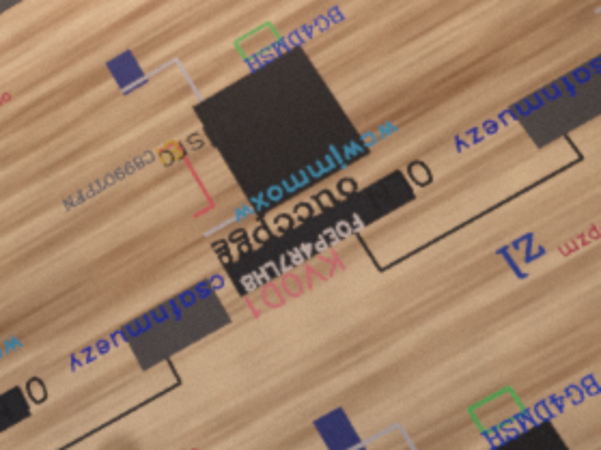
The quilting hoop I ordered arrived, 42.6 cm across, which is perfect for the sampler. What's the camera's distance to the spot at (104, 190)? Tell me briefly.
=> In camera coordinates, the spot at (104, 190) has a depth of 28.6 cm.
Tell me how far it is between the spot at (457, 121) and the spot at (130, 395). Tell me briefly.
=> The distance from the spot at (457, 121) to the spot at (130, 395) is 14.4 cm.
